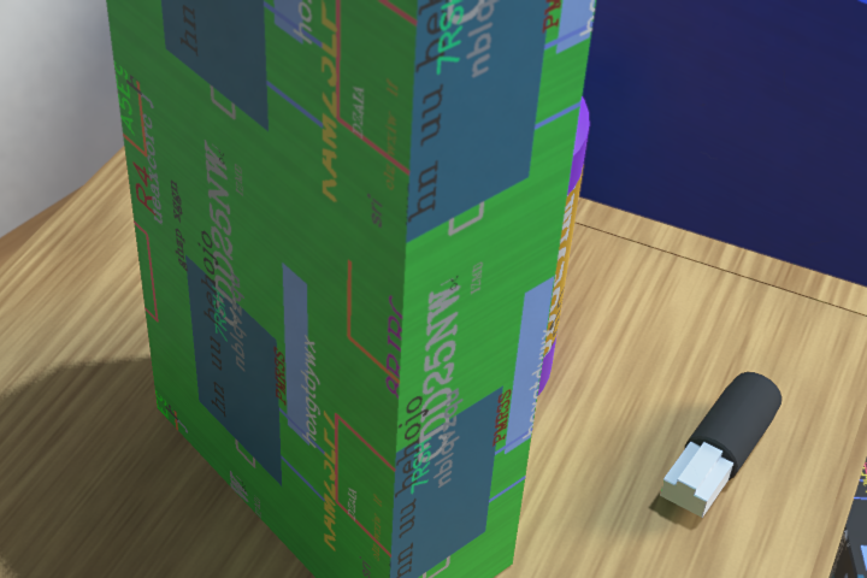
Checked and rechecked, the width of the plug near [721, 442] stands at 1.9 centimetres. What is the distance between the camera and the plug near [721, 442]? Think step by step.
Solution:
Physical size ≈ 1.9 cm (as stated)
Endpoints: (698, 426), (745, 458)
Size in the image = √((745 − 698)² + (458 − 426)²) = 57 px
Focal length ≈ 1430 px
Distance = focal length × physical size ÷ size in the image = 1430 × 1.9 ÷ 57 = 47.7 cm
